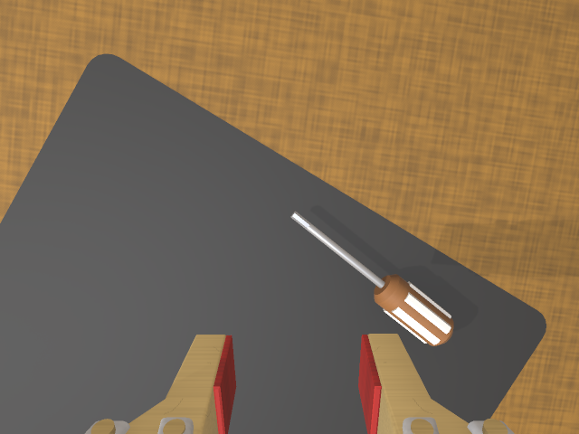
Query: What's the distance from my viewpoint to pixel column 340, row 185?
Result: I'd say 20.4cm.
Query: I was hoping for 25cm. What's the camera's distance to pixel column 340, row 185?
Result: Close to 20.4cm.
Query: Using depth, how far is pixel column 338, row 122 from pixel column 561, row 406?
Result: It comes to 20.8cm.
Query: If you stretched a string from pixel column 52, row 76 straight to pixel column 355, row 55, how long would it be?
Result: Roughly 15.2cm.
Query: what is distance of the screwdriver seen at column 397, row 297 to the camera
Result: About 19.1cm.
